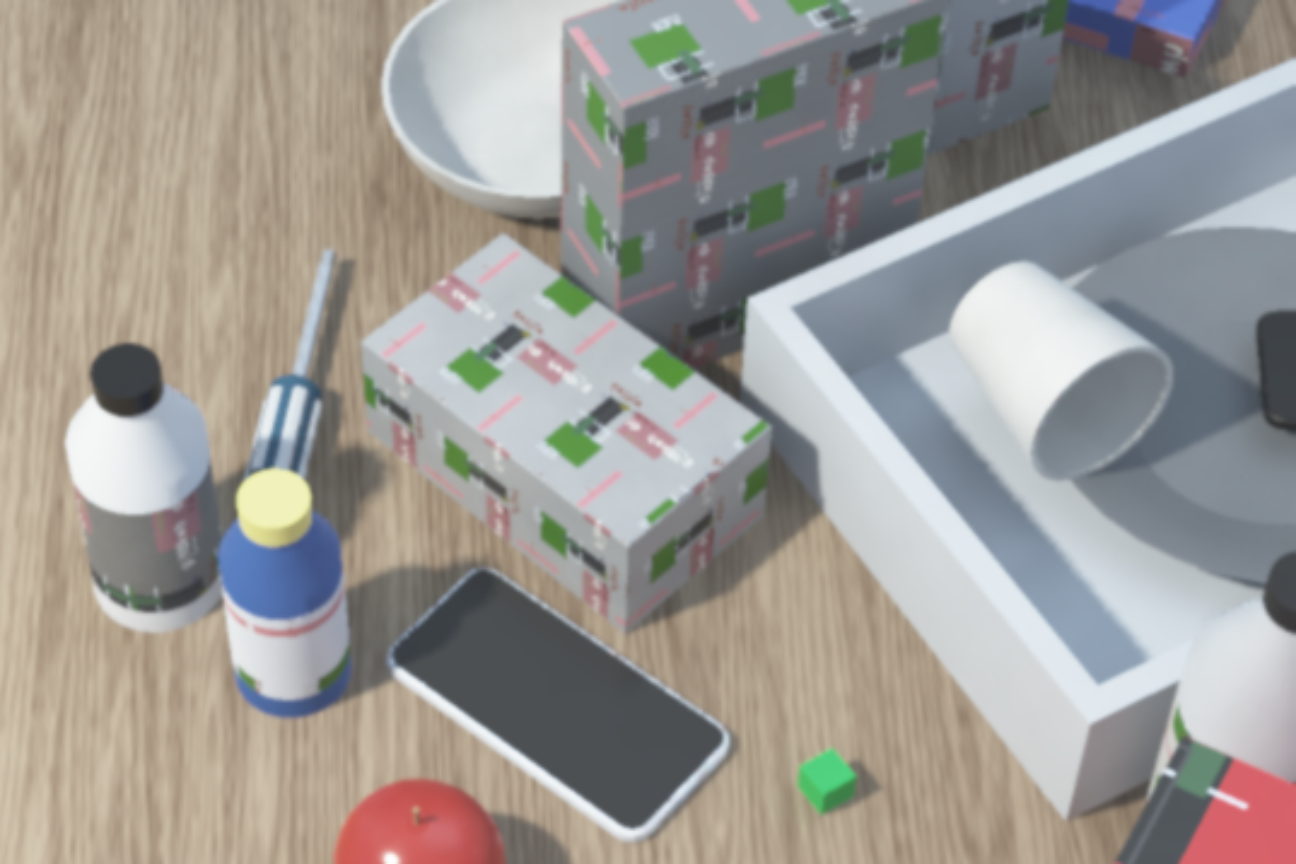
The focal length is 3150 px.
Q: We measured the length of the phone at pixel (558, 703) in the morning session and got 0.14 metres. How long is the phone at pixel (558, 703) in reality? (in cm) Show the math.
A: Real span ≈ 14.0 cm, as given
No estimate is needed, so the answer is 14.0 cm.
